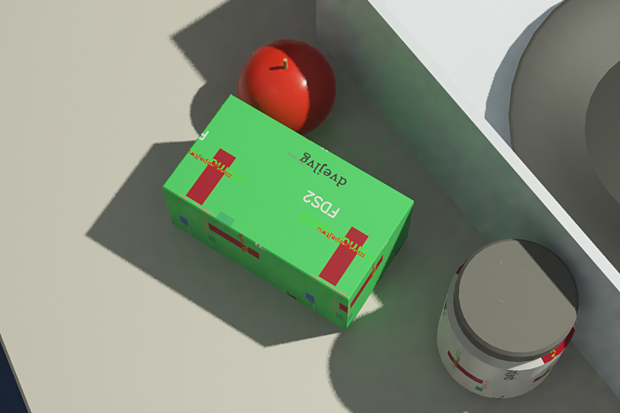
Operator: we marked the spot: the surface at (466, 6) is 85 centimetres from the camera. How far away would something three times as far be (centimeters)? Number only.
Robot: 255
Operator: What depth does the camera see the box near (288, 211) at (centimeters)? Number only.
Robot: 73.4
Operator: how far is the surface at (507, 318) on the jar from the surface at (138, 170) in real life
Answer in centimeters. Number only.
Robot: 26.1
